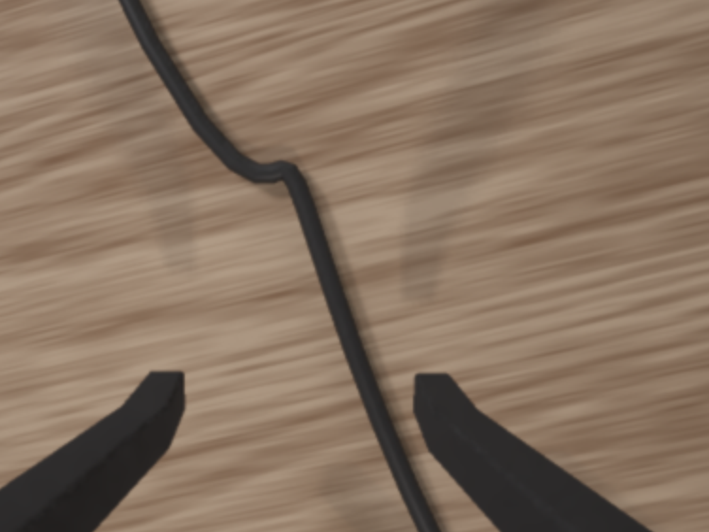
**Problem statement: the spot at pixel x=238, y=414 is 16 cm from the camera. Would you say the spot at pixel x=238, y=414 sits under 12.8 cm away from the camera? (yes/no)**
no

